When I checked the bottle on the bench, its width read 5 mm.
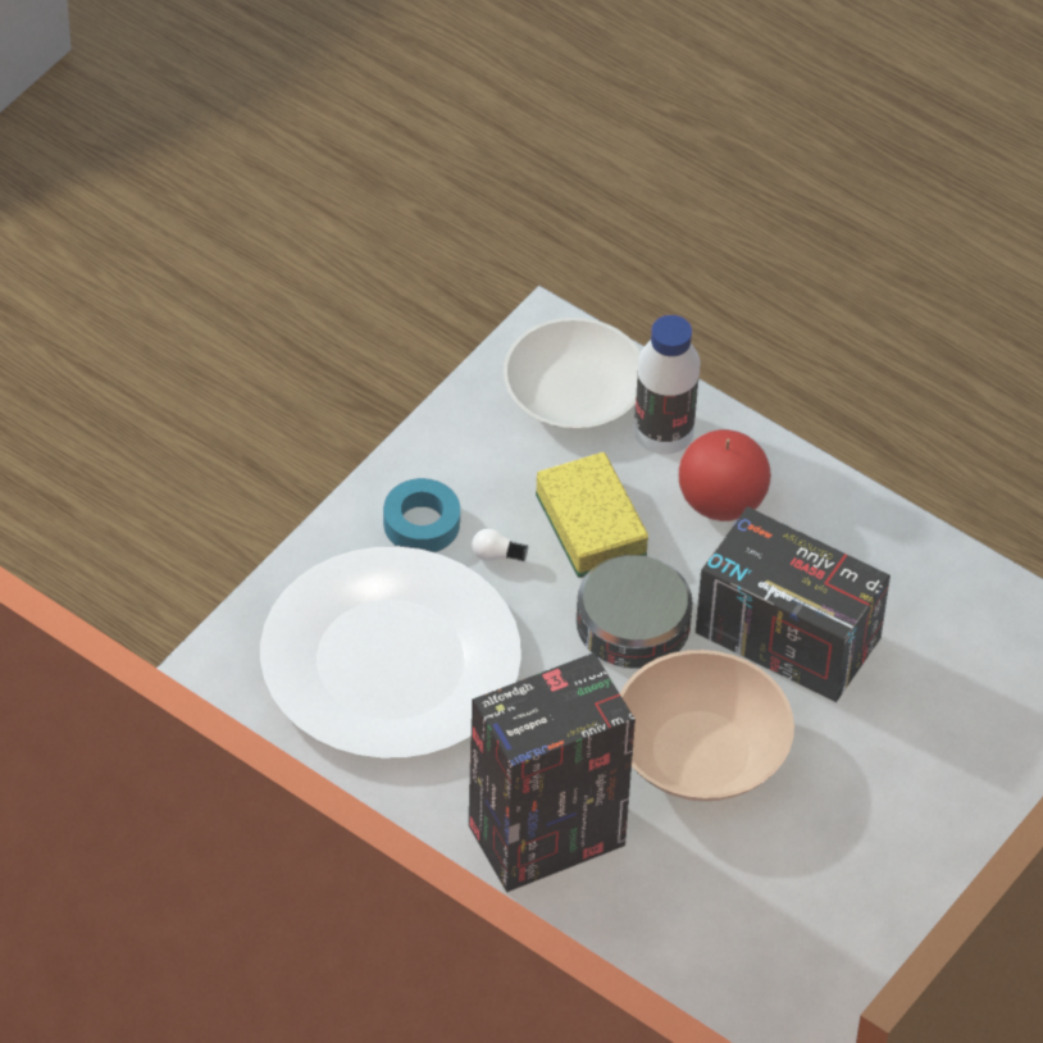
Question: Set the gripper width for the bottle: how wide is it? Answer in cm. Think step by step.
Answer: 5 mm can't be right, so I'll go by the picture.
Distance from the camera: about 340.4 cm
Edge pixels: (636, 382), (698, 387)
Span in pixels = sqrt((698 - 636)^2 + (387 - 382)^2) = 62 px
Focal length: about 4530 px
True span = distance from the camera * span in pixels / focal length = 340.4 * 62 / 4530 = 4.7 cm
